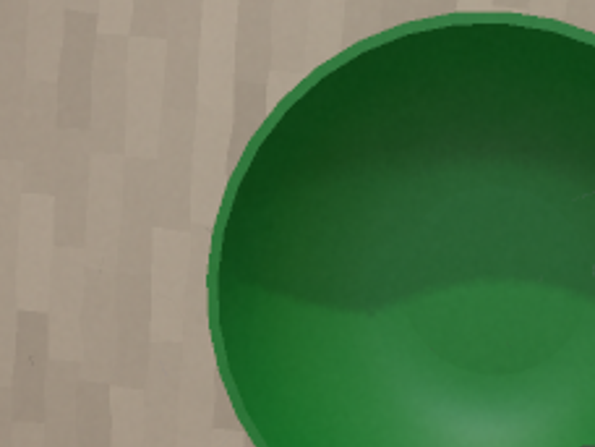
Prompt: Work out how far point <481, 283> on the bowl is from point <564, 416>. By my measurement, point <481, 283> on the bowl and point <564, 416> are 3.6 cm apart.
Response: You said it's 3.6 cm.

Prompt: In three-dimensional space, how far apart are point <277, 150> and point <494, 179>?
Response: It comes to 5 cm.

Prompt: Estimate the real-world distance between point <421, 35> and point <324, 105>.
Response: 2.5 cm

